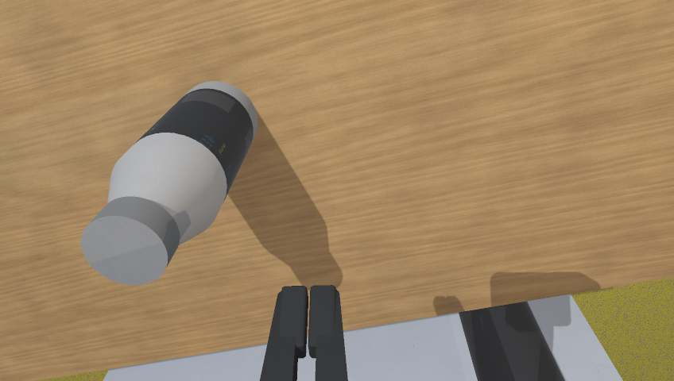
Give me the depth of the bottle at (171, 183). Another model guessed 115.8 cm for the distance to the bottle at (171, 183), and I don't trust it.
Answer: The depth is 17.5 cm.
